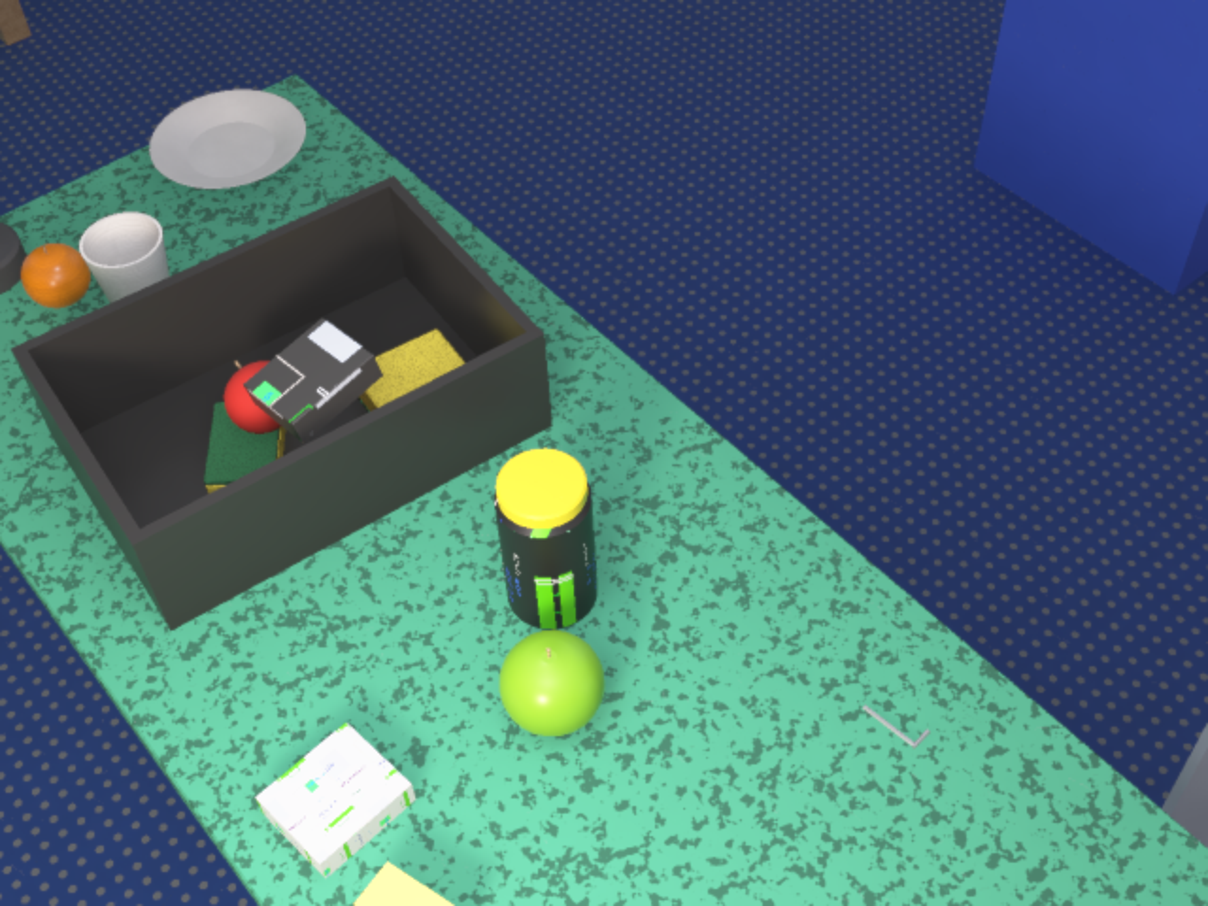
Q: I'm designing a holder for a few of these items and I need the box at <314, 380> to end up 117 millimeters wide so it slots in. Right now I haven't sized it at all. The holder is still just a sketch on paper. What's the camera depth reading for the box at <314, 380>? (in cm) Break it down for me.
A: Real size: about 9.5 cm
Edges: (270, 416), (356, 342)
Apparent size = sqrt((356 - 270)^2 + (416 - 342)^2) = 113 px
Focal length: about 1540 px
Distance from the camera = focal length * real size / apparent size = 1540 * 9.5 / 113 = 129.5 cm
